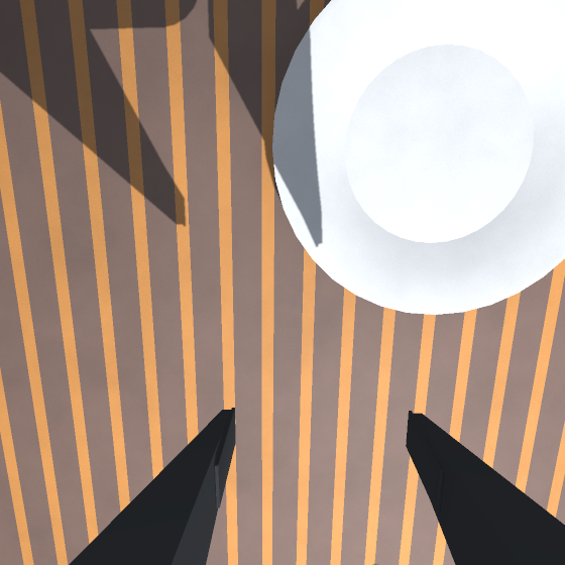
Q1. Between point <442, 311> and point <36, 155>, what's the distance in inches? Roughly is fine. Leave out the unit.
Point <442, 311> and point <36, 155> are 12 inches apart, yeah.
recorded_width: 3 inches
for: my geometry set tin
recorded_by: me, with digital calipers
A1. 12

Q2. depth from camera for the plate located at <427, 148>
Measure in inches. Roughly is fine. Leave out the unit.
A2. 10

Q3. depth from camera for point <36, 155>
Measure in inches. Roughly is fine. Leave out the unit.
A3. 10

